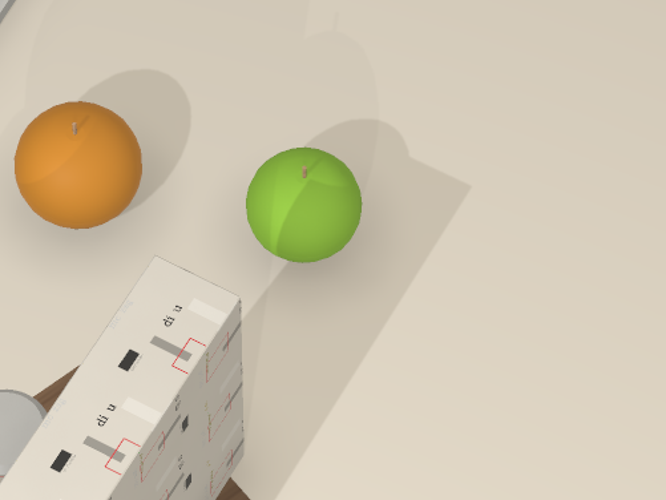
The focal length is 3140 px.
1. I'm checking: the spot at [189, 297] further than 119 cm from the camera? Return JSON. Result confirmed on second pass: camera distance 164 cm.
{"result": true}
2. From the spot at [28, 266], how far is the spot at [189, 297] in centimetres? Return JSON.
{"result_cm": 24}
